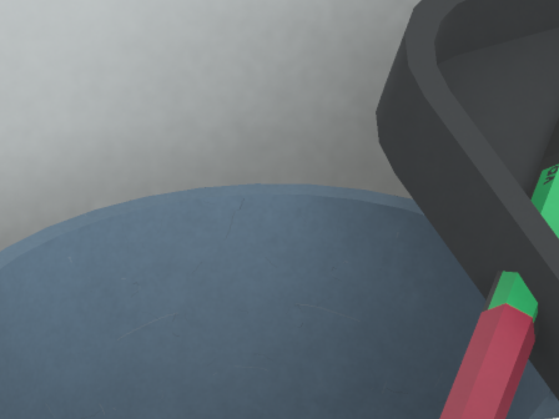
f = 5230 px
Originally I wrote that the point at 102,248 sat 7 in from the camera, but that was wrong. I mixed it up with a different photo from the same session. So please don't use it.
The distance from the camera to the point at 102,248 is 29 in.
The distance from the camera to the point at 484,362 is 26 in.
